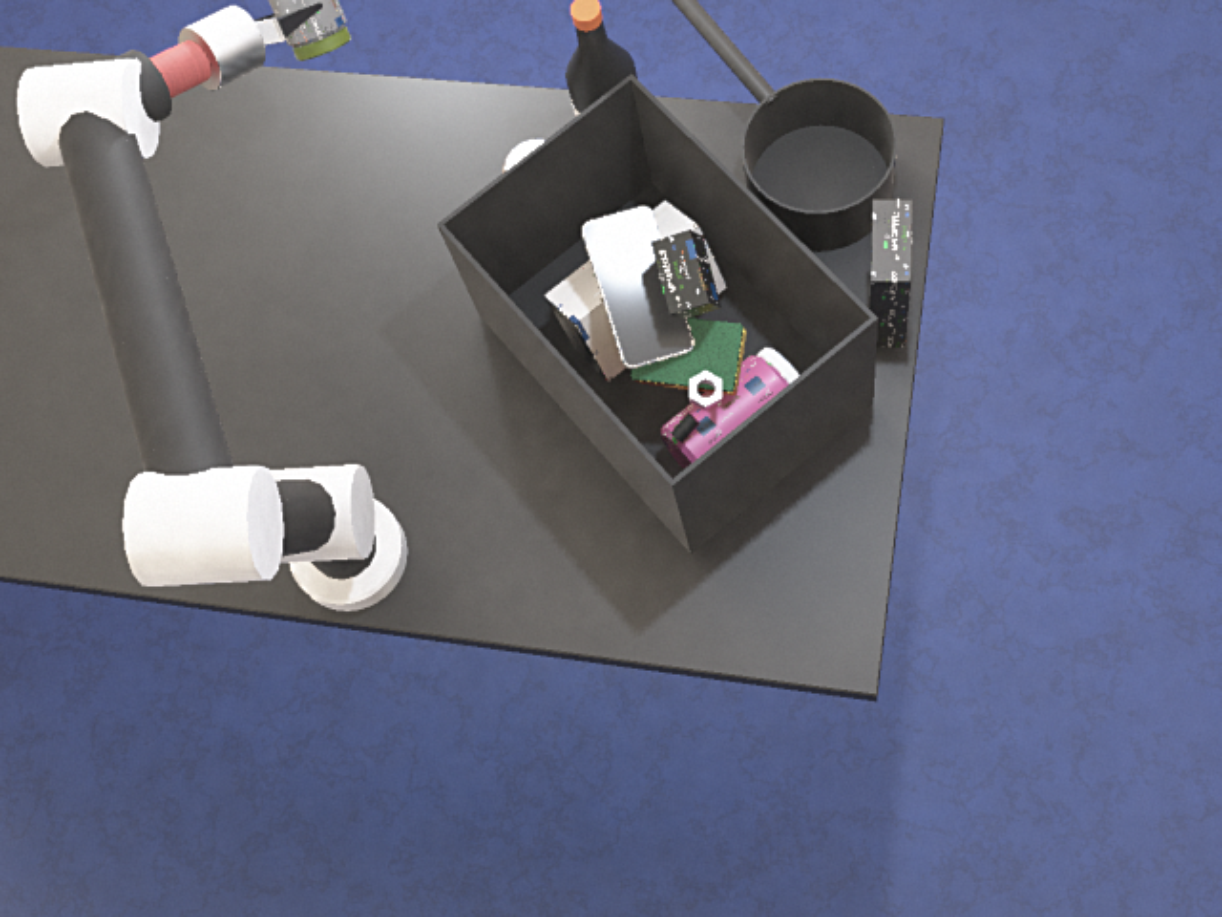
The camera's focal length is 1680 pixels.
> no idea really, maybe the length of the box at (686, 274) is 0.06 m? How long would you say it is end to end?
Approx. 0.08 m
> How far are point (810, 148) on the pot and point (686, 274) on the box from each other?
Approx. 0.36 m
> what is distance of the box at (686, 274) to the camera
Approx. 1.67 m
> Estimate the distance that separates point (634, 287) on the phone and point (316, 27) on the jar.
Approx. 0.43 m
